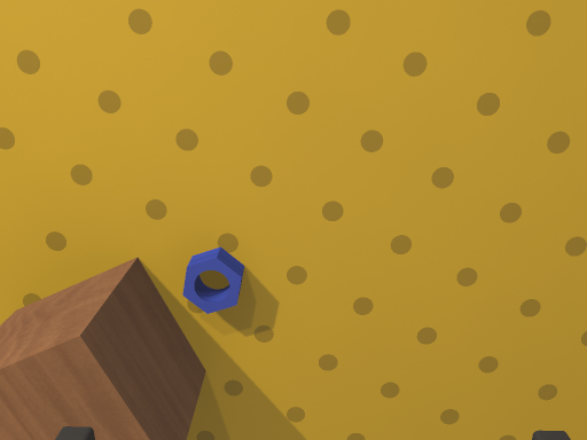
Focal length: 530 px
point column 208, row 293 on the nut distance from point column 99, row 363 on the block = 4.4 centimetres
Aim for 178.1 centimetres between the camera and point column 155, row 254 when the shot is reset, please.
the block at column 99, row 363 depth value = 12.2 centimetres
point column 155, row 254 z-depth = 16.1 centimetres
